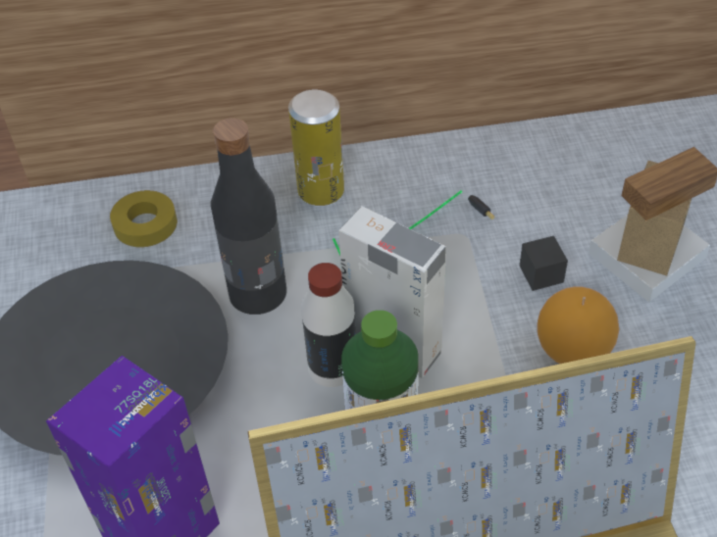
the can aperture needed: 2 inches.
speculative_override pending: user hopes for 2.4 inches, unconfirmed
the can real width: 2 inches.
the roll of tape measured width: 2.6 inches.
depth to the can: 43.5 inches.
